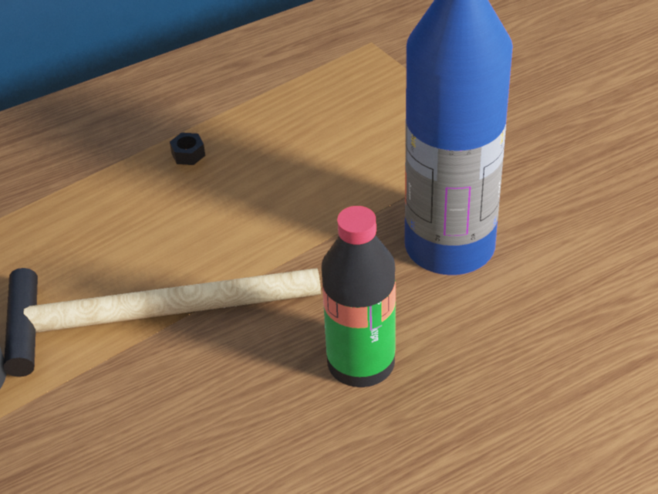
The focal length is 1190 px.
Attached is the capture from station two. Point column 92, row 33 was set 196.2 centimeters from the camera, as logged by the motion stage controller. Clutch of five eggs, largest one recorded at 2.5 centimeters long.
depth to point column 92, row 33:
196.2 centimeters.
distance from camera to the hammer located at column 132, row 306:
128.4 centimeters.
